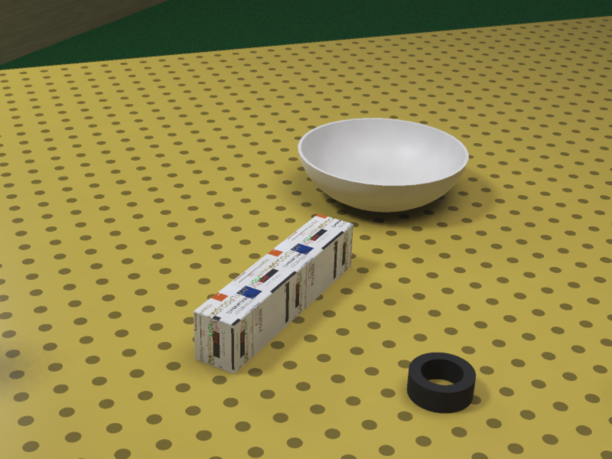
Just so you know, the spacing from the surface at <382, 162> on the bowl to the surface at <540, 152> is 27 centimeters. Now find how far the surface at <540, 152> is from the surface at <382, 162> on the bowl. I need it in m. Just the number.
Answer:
0.27
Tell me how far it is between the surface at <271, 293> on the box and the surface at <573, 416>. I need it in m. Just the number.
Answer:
0.319
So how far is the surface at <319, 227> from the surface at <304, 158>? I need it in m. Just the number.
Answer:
0.177
